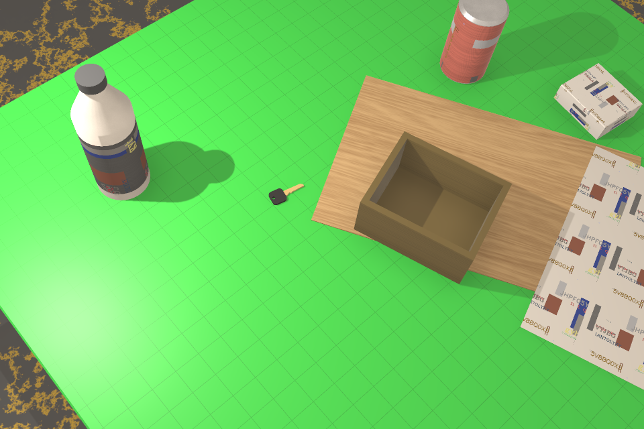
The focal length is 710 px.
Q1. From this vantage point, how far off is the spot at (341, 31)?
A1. 104 centimetres.

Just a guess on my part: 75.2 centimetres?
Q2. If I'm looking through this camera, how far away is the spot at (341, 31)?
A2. 104 centimetres.

